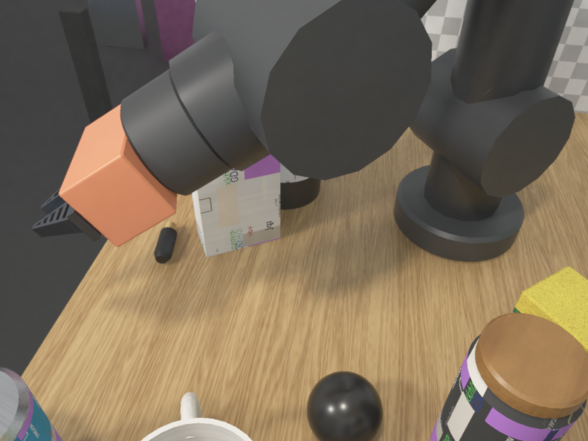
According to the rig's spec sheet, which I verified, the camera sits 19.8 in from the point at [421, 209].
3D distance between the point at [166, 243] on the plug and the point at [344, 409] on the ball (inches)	9.6
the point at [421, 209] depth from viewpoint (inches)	19.8
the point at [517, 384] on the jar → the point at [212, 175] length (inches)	7.8
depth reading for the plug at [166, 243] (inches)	19
